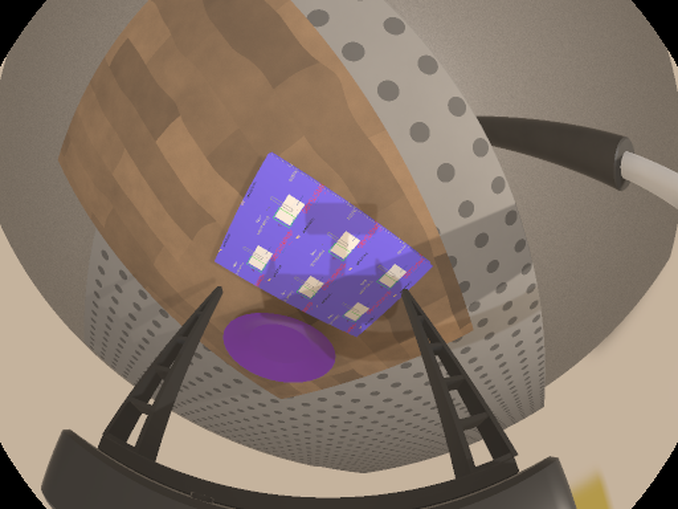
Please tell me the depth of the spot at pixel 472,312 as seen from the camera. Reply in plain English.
Its depth is about 30.7 cm.
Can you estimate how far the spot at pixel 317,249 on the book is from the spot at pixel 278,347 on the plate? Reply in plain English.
roughly 18.3 cm
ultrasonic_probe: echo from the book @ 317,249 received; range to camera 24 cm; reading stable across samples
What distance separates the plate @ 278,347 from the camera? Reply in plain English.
That's 32.7 cm.
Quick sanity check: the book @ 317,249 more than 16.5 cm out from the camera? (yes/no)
yes
